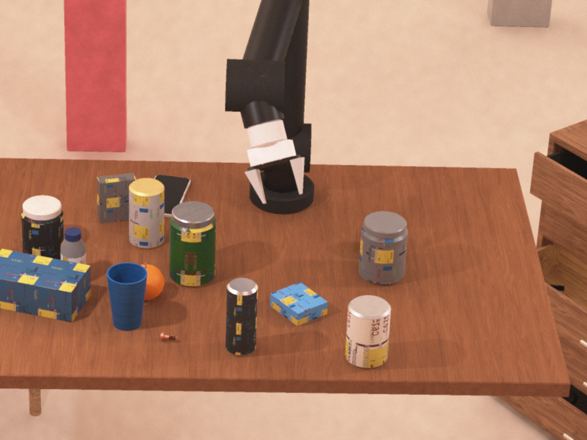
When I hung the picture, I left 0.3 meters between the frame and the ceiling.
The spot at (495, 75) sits 6.6 meters from the camera.
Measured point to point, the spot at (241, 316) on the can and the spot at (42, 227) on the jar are 0.5 meters apart.
